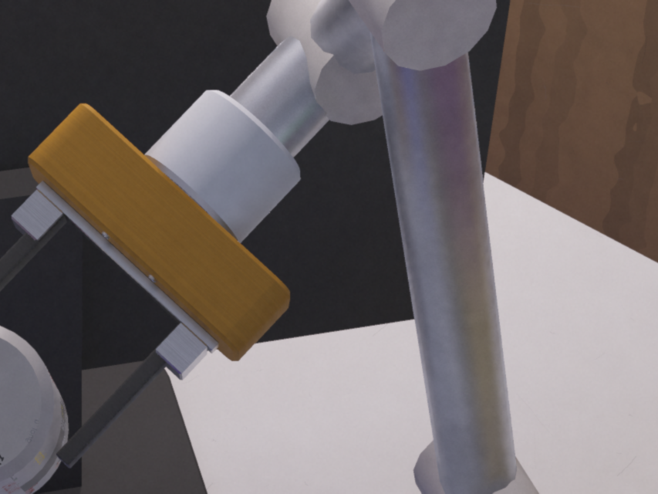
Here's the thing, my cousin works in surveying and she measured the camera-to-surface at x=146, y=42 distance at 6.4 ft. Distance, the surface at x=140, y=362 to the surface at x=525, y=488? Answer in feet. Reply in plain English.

The surface at x=140, y=362 and the surface at x=525, y=488 are 1.5 ft apart.

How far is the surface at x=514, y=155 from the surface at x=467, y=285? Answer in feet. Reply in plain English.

A string stretched from the surface at x=514, y=155 to the surface at x=467, y=285 would measure 4.3 ft.

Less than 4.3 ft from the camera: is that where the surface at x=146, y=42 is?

No.

